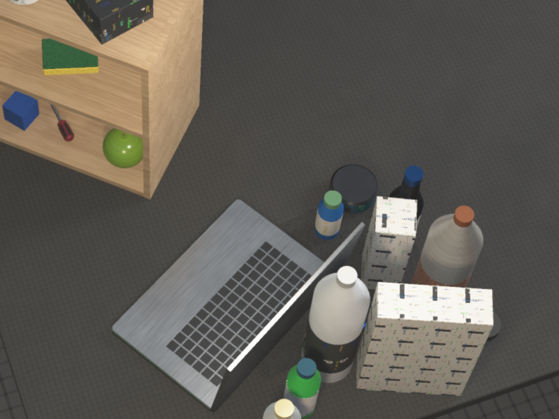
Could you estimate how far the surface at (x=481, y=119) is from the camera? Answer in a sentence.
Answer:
It's about 2.74 m away.
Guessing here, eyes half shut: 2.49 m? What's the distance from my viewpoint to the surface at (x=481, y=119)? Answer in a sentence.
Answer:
The camera is 2.74 m from the surface at (x=481, y=119).
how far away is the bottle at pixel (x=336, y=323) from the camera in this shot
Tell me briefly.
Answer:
Around 2.25 m.
